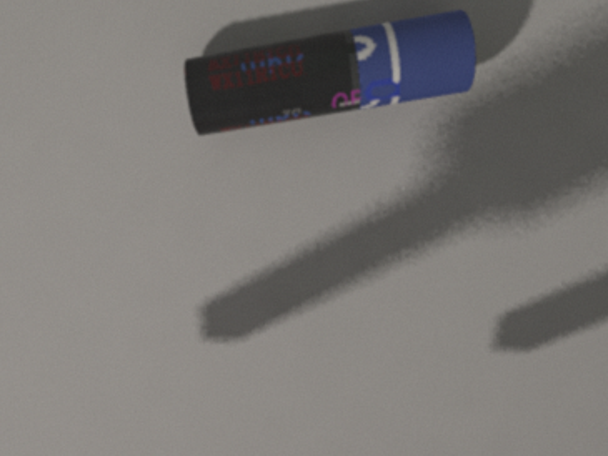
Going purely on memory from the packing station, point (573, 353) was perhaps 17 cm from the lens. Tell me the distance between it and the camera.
roughly 16 cm
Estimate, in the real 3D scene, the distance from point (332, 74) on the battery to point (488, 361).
roughly 8.6 cm
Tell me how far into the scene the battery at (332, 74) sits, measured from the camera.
roughly 11.2 cm
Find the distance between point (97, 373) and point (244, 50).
roughly 8.9 cm
